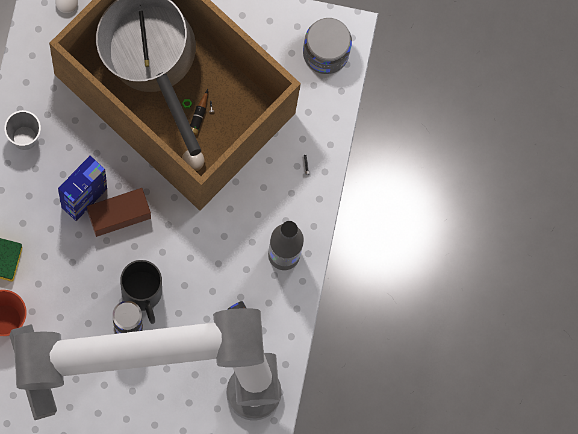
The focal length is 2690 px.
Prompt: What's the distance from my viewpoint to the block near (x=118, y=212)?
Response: 4.96m.

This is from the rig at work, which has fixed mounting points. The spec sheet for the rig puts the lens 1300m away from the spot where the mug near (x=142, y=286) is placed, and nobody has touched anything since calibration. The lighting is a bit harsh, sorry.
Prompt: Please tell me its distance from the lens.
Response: About 4.99m, going by the photo. Is 1300m a typo?

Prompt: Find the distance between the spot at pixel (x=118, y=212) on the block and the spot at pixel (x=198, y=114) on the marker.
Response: 0.25m.

